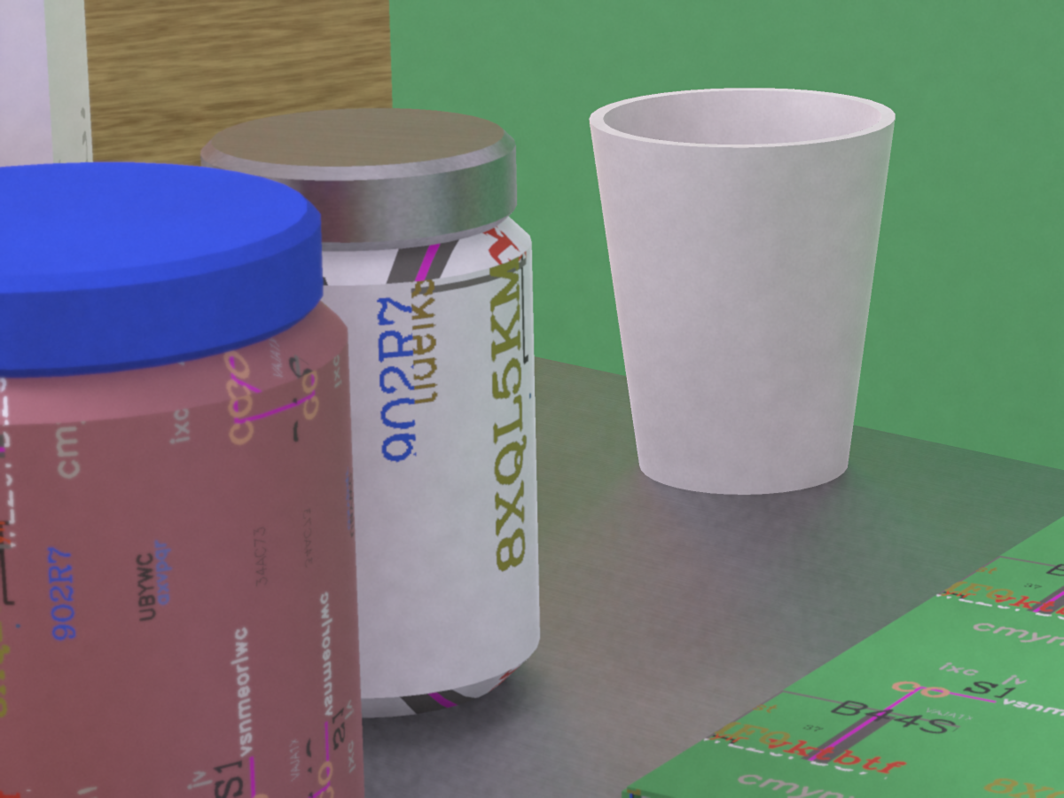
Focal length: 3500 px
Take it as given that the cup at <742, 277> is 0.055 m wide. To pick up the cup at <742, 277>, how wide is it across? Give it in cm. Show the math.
Real span ≈ 5.5 cm (as stated)
No estimate is needed, so the answer is 5.5 cm.
